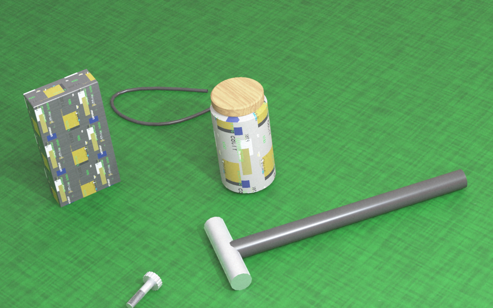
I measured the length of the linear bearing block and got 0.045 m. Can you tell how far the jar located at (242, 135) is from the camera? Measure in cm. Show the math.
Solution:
Physical size: about 15.4 cm
Edges: (235, 78), (249, 193)
Size in pixels = sqrt((249 - 235)^2 + (193 - 78)^2) = 116 px
Focal length: about 1180 px
Depth = focal length * physical size / size in pixels = 1180 * 15.4 / 116 = 156.7 cm
